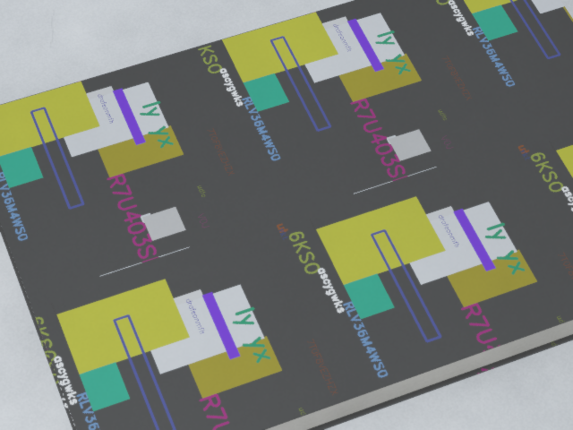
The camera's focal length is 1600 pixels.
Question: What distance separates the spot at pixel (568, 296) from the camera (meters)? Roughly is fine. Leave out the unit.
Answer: 0.5

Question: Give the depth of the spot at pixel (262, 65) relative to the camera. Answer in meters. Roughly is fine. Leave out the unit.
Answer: 0.54

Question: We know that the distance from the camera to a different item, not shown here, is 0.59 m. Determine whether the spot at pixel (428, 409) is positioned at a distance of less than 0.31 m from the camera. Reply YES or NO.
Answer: NO

